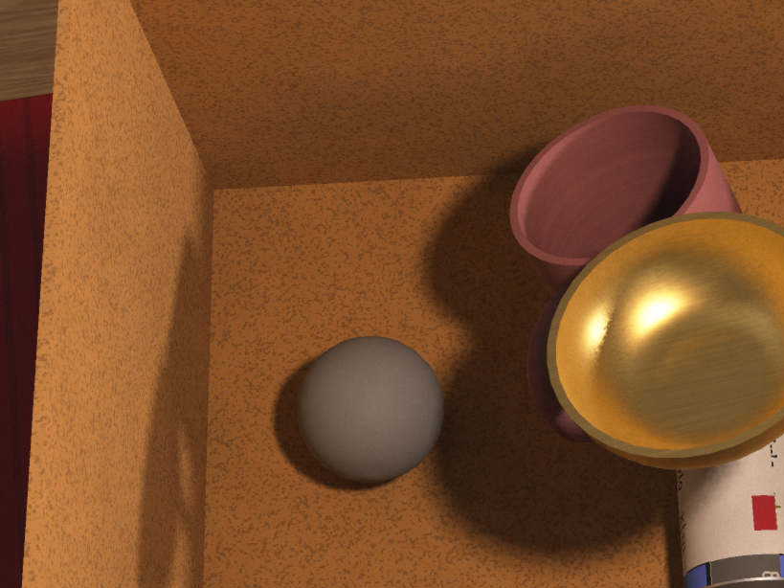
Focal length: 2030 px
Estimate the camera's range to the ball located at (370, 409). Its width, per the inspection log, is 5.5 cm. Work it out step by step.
Actual size ~ 5.5 cm (given)
Opposite edges: (319, 460), (422, 357)
Size in pixels = sqrt((422 - 319)**2 + (460 - 357)**2) = 146 px
Depth = focal length * actual size / size in pixels = 2030 * 5.5 / 146 = 76.5 cm
